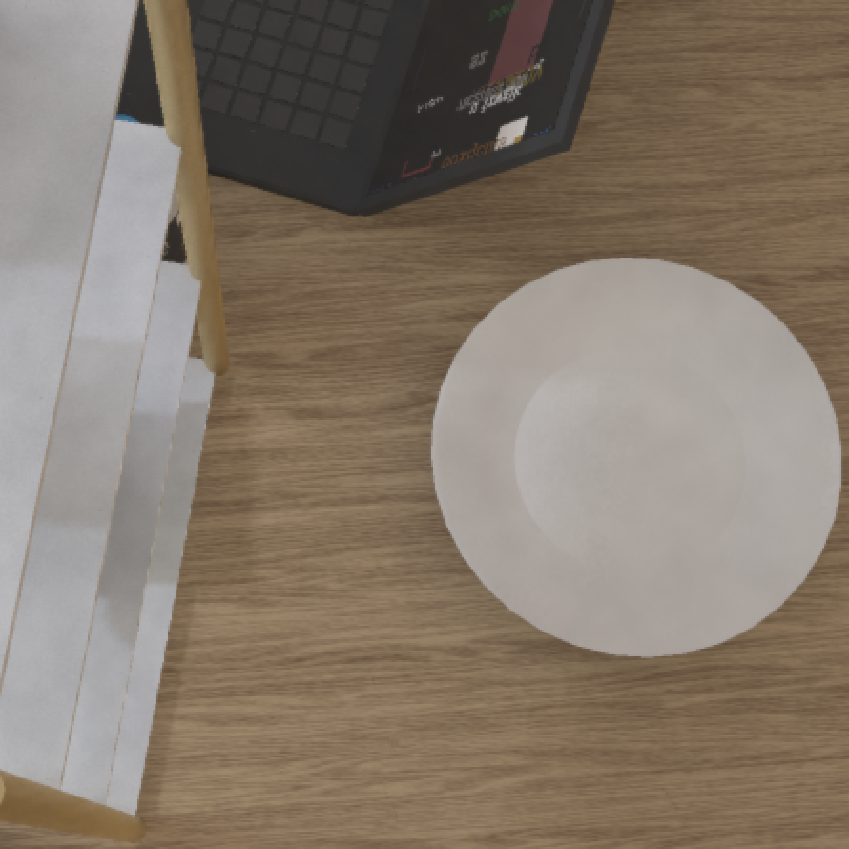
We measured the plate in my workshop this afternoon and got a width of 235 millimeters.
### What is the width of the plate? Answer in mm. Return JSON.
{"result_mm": 235}

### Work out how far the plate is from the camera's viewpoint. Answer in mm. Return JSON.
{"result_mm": 1070}

